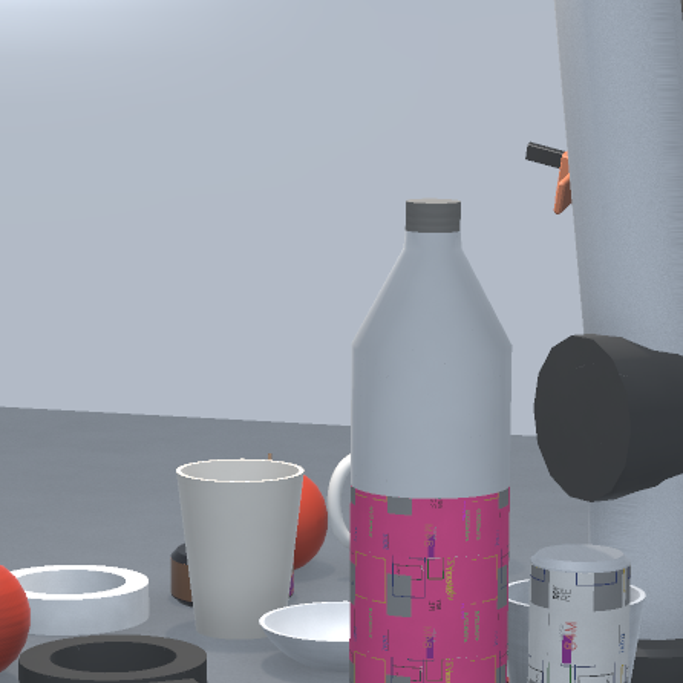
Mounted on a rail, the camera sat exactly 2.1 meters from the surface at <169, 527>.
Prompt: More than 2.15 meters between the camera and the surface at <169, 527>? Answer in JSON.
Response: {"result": false}

